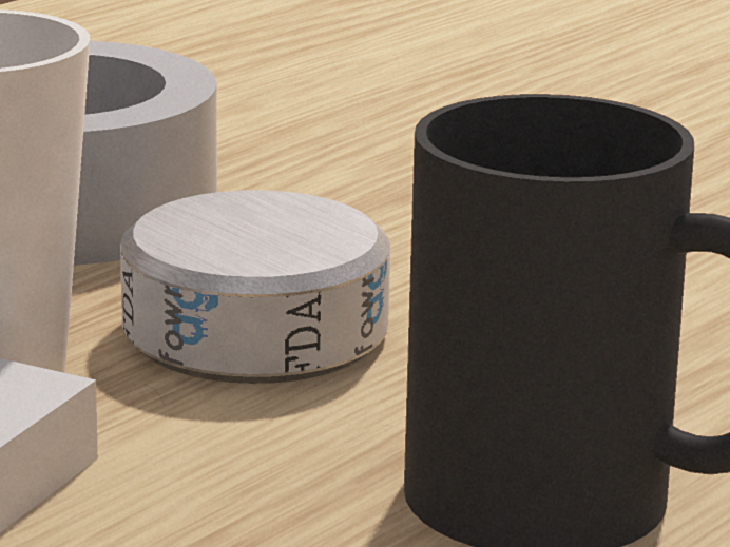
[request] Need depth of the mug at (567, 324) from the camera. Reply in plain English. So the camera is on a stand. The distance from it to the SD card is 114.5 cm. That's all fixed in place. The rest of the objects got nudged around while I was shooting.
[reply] The camera is 57.4 cm from the mug at (567, 324).
